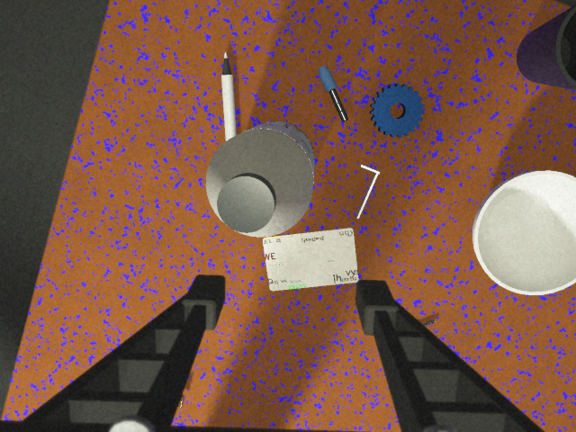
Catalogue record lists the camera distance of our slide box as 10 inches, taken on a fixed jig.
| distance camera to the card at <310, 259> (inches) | 19.5 |
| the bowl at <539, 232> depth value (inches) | 18.6 |
